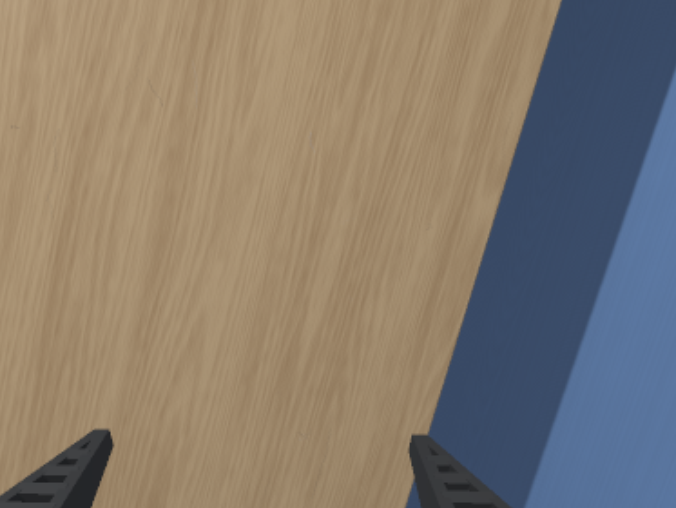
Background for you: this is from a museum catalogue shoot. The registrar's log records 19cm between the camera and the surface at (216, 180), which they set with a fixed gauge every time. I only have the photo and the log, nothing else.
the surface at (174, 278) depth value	18.6cm
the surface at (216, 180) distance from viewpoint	19cm
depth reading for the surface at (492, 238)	63.4cm
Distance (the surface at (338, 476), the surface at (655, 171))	40.4cm
